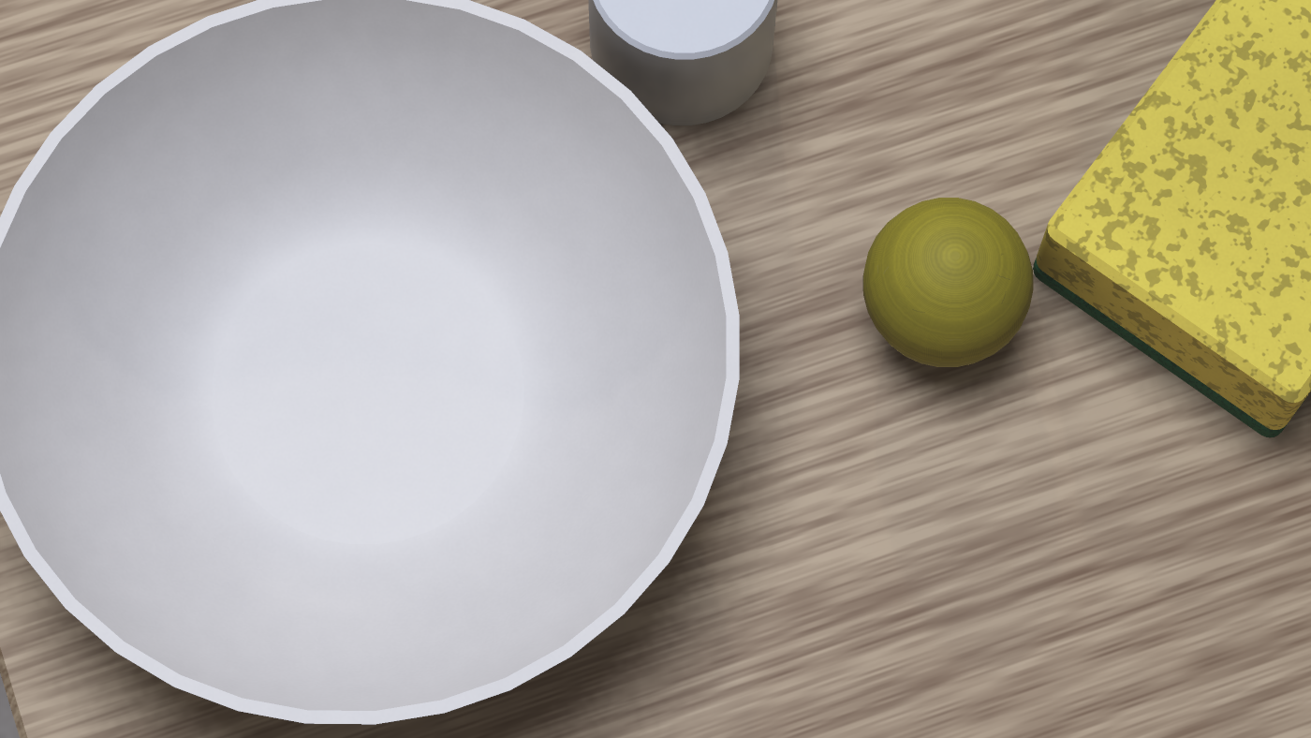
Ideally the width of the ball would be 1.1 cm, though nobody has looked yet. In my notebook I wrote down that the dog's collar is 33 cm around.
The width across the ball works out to 3.9 cm.
